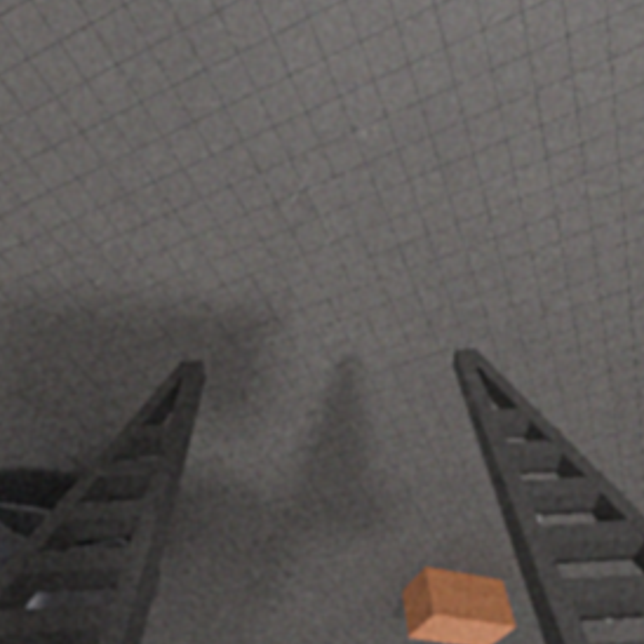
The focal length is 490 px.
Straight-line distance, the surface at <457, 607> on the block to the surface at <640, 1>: 0.32 metres.
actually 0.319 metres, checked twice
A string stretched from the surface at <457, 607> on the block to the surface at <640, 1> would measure 0.319 metres.
